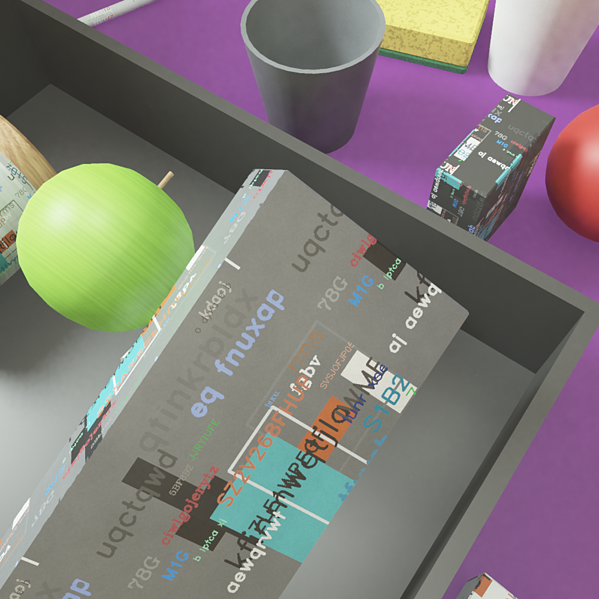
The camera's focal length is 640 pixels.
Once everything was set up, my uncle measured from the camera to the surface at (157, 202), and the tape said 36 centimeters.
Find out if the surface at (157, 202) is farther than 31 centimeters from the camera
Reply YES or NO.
YES

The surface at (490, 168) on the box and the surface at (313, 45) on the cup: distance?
The distance from the surface at (490, 168) on the box to the surface at (313, 45) on the cup is 23 centimeters.

